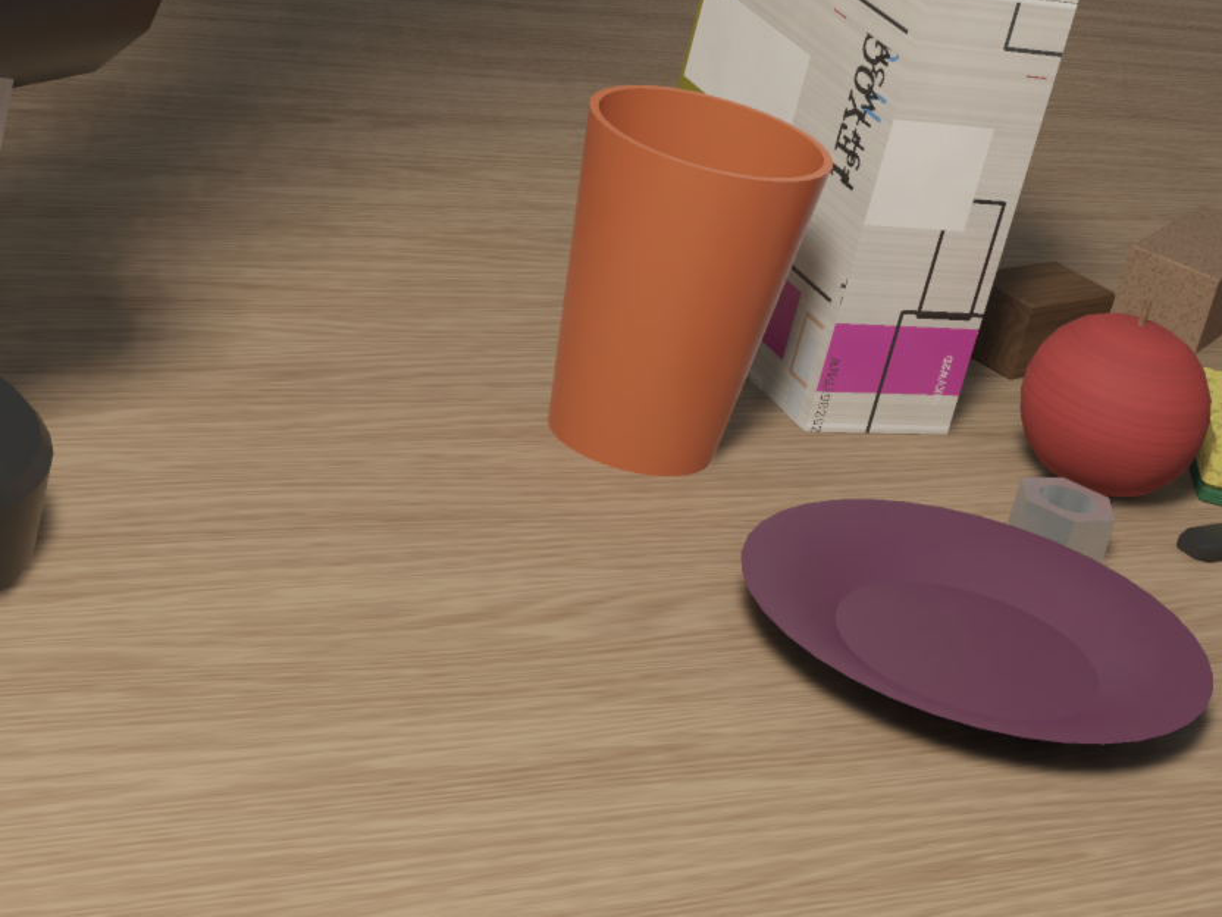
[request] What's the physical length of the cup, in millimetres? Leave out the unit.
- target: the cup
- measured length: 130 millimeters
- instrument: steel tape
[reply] 130
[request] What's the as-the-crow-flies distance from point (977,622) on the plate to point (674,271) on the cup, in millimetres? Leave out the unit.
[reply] 147
